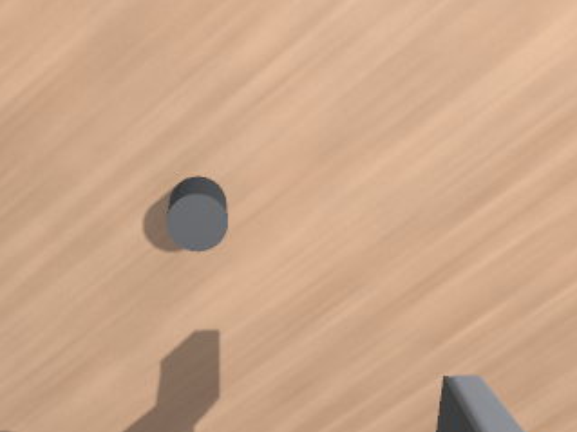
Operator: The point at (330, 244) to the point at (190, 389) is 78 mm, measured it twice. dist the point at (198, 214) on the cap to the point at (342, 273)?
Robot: 63 mm
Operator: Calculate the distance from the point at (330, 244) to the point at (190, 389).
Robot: 78 mm
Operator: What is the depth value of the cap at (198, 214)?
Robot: 235 mm
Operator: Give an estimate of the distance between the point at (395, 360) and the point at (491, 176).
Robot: 77 mm
